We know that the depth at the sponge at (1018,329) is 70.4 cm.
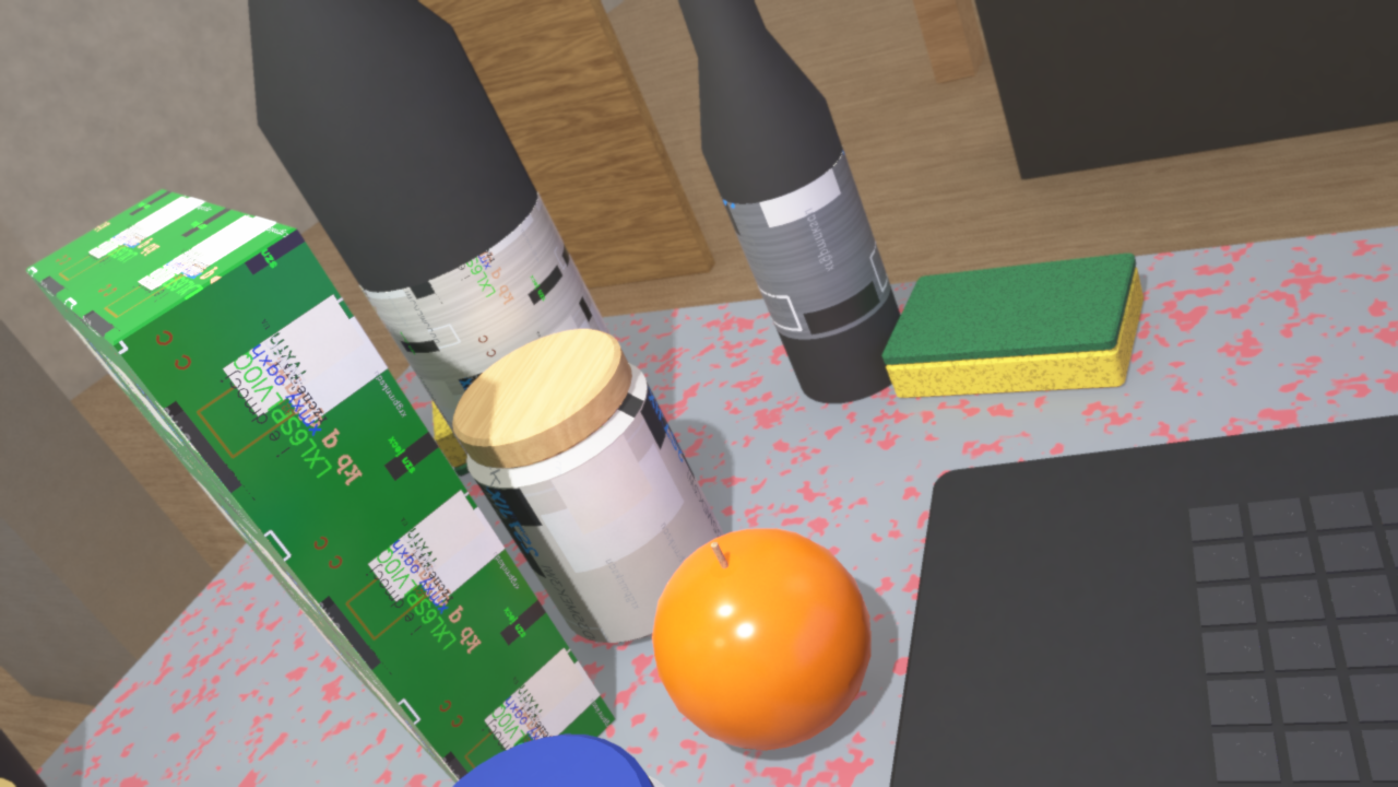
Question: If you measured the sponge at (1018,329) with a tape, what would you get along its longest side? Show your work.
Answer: Depth = 70.4 cm (given)
Endpoints: (886, 346), (1139, 317)
Size in the image = sqrt((1139 - 886)^2 + (346 - 317)^2) = 255 px
Focal length ≈ 1130 px
Physical size = depth * size in the image / focal length = 70.4 * 255 / 1130 = 15.9 cm
